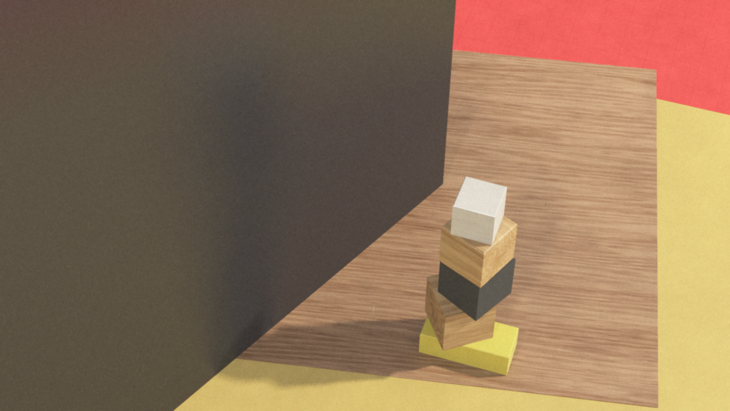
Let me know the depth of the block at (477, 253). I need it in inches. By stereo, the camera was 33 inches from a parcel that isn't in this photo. 32.3
